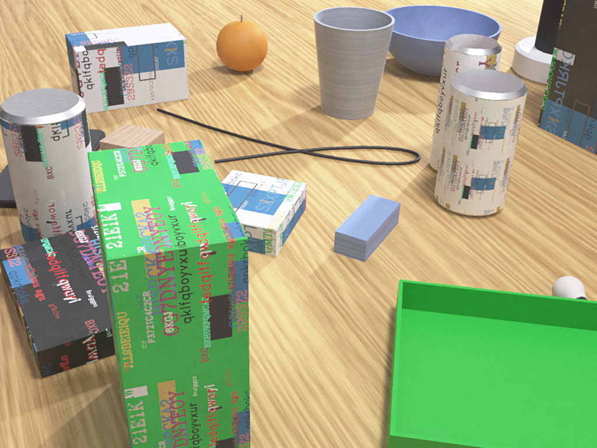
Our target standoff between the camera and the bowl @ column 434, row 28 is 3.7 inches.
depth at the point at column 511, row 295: 21.1 inches
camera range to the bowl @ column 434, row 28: 41.7 inches
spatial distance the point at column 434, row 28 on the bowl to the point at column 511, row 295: 24.5 inches
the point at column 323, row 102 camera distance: 34.1 inches
